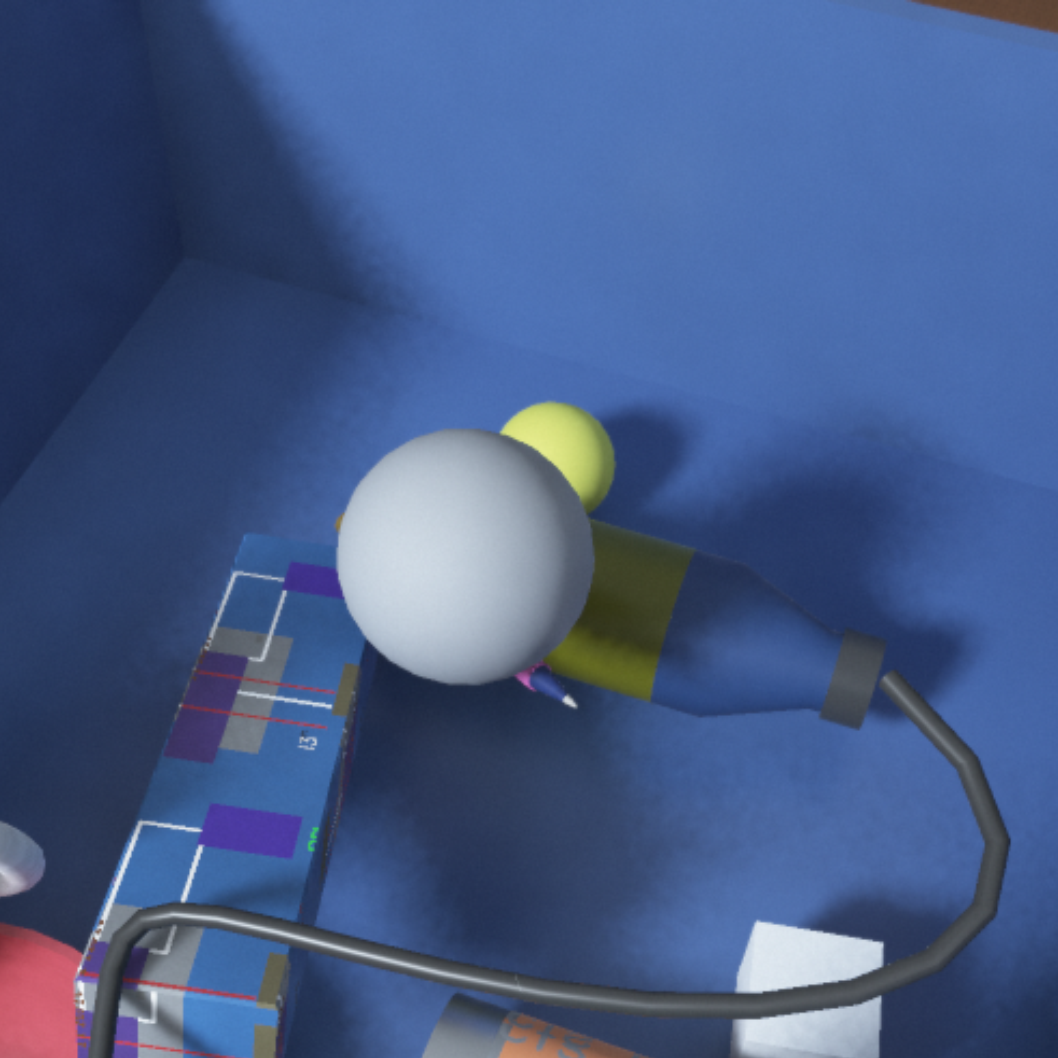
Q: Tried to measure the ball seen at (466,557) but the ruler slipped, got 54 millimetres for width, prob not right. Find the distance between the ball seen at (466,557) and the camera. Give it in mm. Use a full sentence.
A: Measured from the camera, the ball seen at (466,557) is 373 mm away.
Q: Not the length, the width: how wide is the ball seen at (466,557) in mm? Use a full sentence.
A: Edge to edge, the ball seen at (466,557) spans 64 mm.
